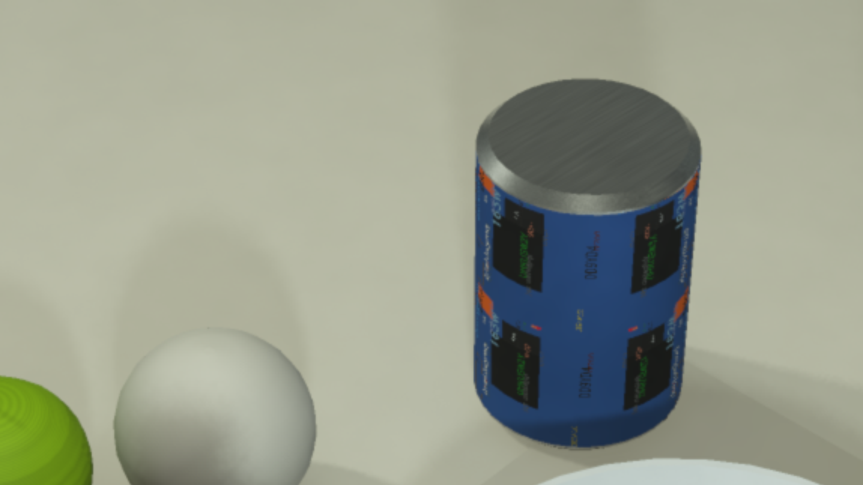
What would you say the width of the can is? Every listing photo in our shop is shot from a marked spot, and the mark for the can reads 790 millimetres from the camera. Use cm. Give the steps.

Depth ≈ 79.0 cm, as given
Endpoints: (476, 263), (691, 265)
Size in pixels = √((691 − 476)² + (265 − 263)²) = 215 px
Focal length ≈ 2360 px
True size = depth × size in pixels ÷ focal length = 79.0 × 215 ÷ 2360 = 7.2 cm
